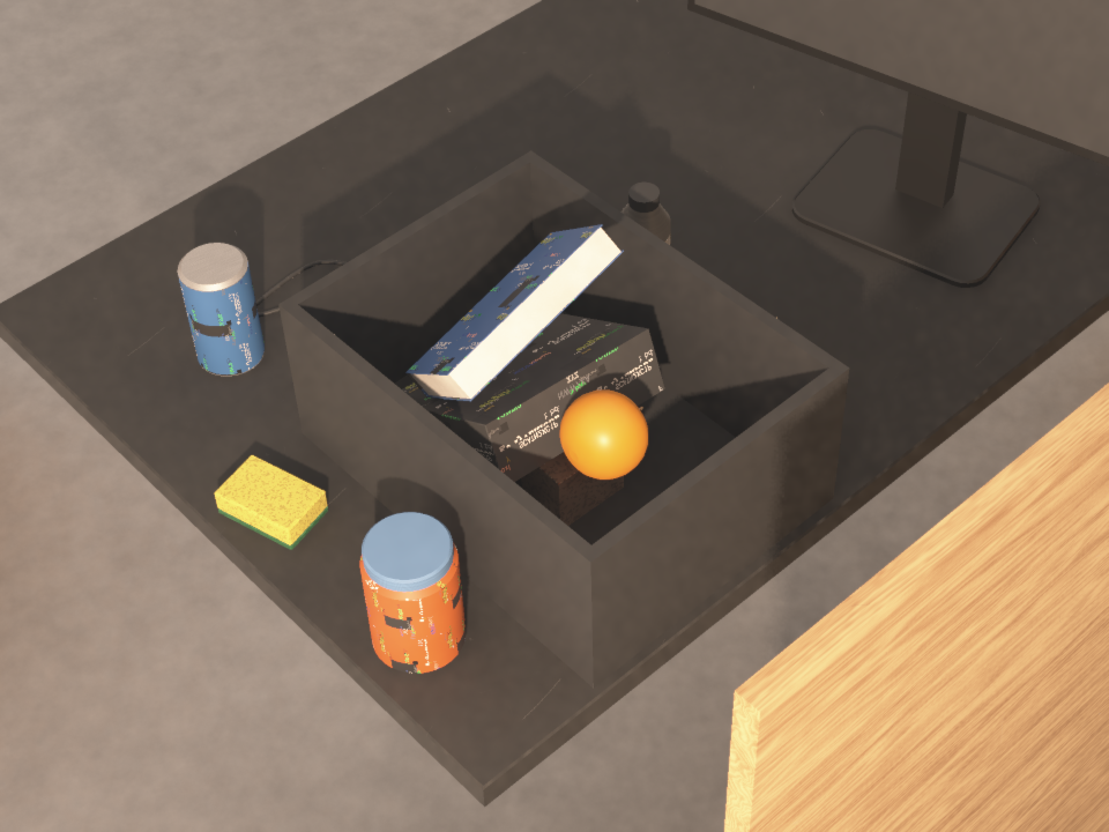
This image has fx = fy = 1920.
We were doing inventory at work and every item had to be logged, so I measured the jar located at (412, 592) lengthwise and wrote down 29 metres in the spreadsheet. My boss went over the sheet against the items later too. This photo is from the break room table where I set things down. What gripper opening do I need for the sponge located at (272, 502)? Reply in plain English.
Somewhere near 0.06 metres.

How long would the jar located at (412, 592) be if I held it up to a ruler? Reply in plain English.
29 metres can't be right. It looks like about 0.14 metres.

